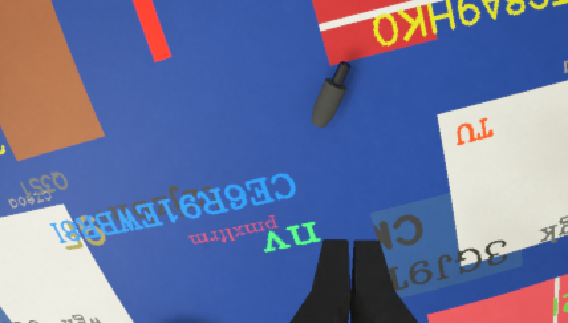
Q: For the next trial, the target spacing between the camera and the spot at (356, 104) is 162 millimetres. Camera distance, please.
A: The spot at (356, 104) sits about 234 millimetres away.
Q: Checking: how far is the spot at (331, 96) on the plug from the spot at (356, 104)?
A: Close to 18 millimetres.
